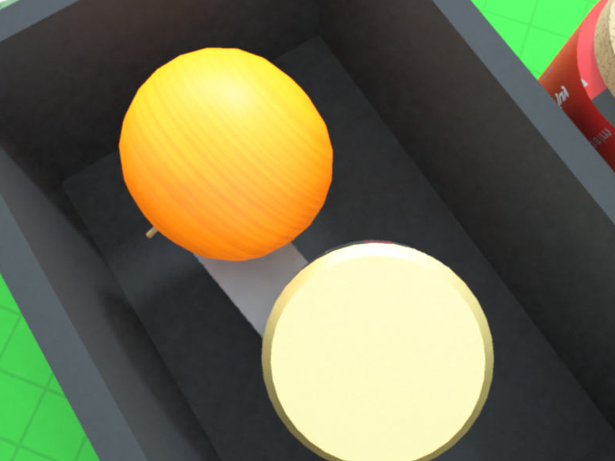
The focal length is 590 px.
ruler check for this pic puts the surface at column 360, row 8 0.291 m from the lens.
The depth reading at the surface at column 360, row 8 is 0.291 m.
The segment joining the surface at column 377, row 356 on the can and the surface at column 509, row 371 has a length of 0.129 m.
